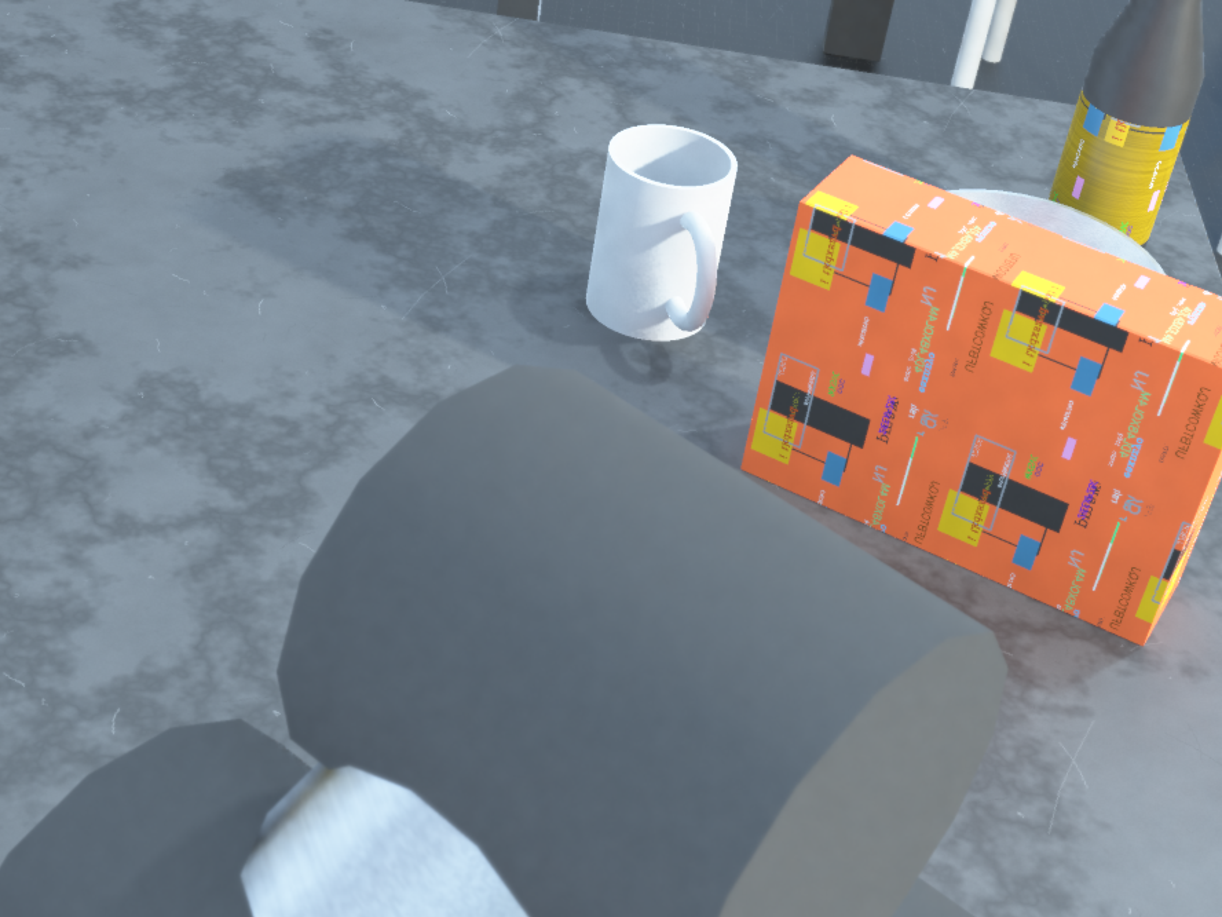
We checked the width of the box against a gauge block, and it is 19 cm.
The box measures 19 cm across.
